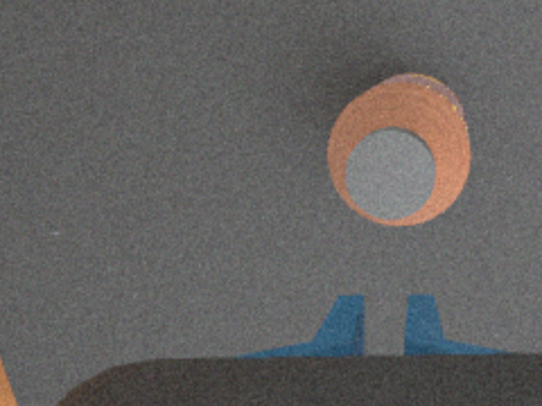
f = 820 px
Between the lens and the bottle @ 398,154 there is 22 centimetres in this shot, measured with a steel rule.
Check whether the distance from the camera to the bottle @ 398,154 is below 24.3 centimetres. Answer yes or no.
yes
